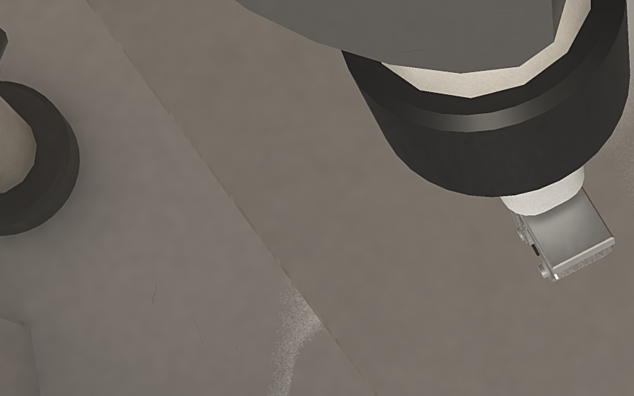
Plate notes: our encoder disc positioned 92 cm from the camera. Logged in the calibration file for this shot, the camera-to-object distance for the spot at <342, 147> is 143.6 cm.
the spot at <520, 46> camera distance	19.3 cm
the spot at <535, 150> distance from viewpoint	26 cm
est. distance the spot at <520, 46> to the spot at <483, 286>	122.2 cm
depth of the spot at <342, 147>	143.6 cm
